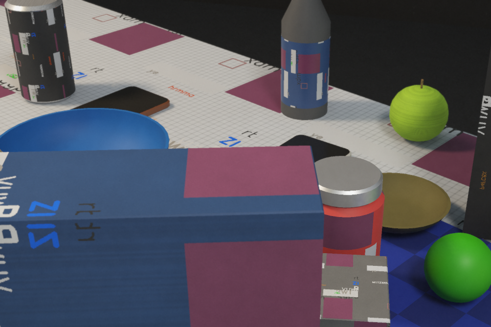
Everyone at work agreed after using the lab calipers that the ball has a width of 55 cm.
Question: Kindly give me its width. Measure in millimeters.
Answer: About 55 millimetres, going by the photo. Is 55 cm a typo?

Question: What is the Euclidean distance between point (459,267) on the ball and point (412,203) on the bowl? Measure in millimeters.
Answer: About 167 millimetres.

